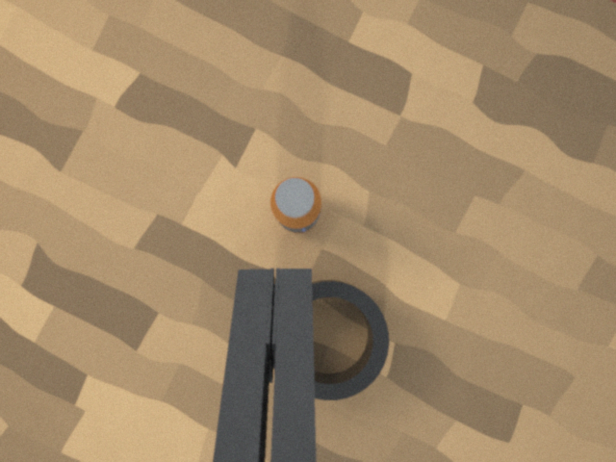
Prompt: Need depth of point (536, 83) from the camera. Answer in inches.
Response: 21.5

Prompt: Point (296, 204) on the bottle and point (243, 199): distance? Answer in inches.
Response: 5.1

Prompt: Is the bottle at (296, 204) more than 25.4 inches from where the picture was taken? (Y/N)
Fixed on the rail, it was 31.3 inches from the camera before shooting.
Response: Y.

